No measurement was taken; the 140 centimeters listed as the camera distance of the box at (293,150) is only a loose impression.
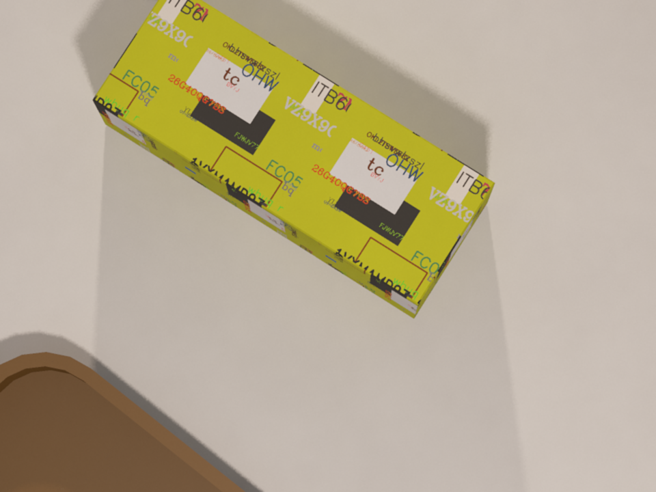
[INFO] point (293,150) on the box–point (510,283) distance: 15 centimeters
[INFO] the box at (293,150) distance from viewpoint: 125 centimeters
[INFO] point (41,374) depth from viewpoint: 131 centimeters
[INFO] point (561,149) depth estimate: 132 centimeters
